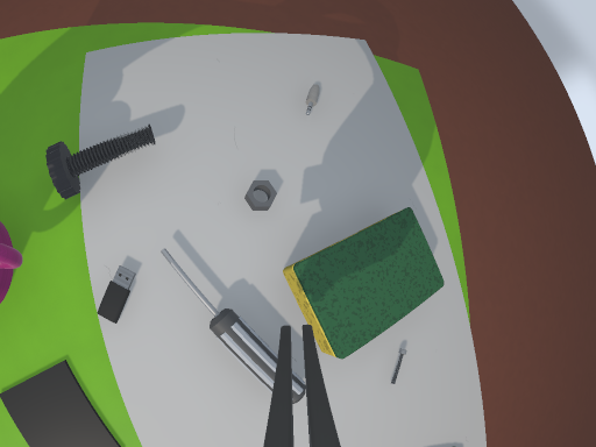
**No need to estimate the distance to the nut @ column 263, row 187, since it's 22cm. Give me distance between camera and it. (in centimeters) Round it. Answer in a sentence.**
The nut @ column 263, row 187 has a depth from the camera of 22cm.

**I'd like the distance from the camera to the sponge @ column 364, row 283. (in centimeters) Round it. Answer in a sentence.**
The sponge @ column 364, row 283 has a depth from the camera of 20cm.

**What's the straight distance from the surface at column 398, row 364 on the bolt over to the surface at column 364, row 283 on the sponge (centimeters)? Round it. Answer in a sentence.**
In the real scene, the surface at column 398, row 364 on the bolt and the surface at column 364, row 283 on the sponge are separated by 9cm, point to point.

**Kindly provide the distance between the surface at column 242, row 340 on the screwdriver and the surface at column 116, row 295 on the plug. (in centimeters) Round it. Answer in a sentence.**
The distance from the surface at column 242, row 340 on the screwdriver to the surface at column 116, row 295 on the plug is 9cm.

